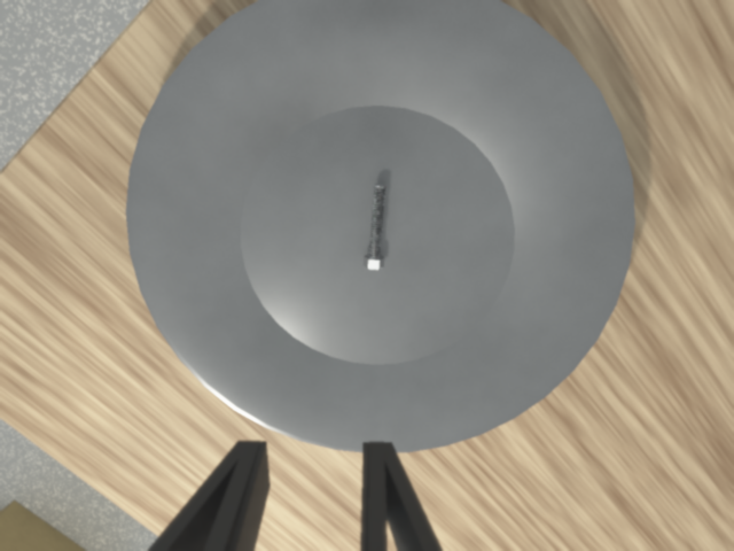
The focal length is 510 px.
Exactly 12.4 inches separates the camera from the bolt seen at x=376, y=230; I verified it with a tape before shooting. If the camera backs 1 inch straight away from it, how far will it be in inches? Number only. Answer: 13.4
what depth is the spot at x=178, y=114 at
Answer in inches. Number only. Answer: 11.2
